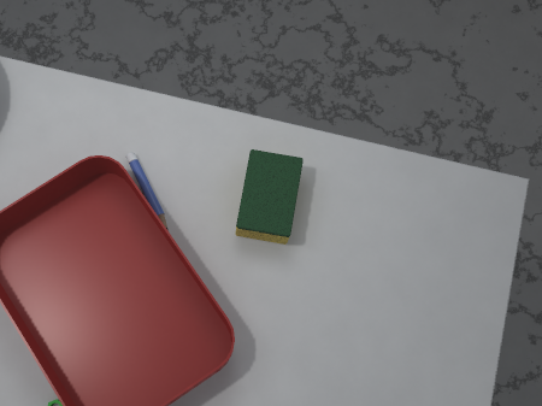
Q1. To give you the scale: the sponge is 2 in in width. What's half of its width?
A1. It works out to 1 in.

